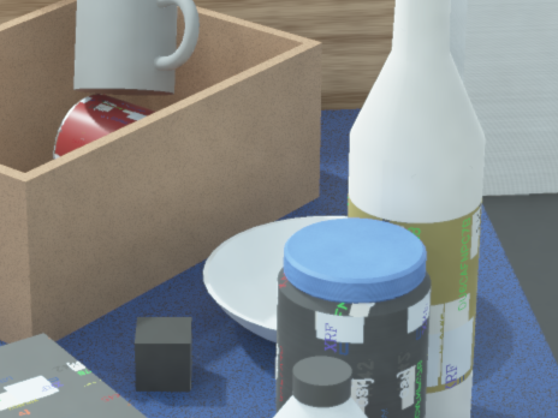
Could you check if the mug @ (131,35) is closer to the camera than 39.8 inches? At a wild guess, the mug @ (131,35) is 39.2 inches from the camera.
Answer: No.
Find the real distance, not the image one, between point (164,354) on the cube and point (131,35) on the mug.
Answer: 10.9 inches.
